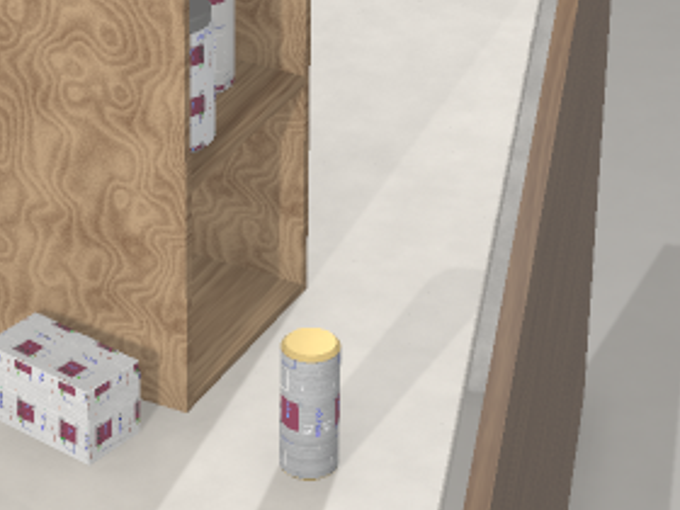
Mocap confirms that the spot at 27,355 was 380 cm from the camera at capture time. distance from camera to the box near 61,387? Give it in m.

It's 3.76 m away.

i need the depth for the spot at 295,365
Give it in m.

That's 3.69 m.

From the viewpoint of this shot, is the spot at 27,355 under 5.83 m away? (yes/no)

yes

